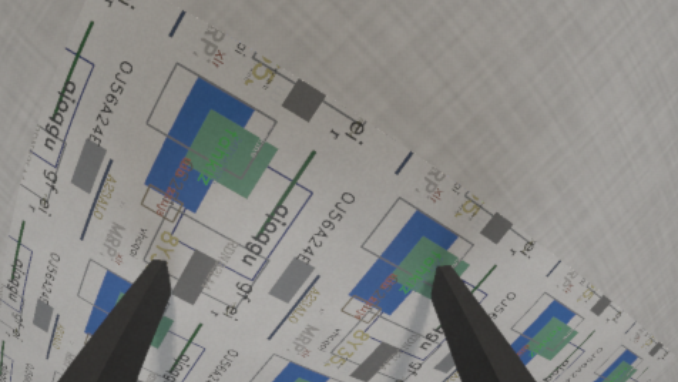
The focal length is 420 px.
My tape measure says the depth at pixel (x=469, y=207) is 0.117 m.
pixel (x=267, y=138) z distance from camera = 0.105 m
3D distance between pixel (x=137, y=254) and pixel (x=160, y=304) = 0.019 m
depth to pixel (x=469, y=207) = 0.117 m
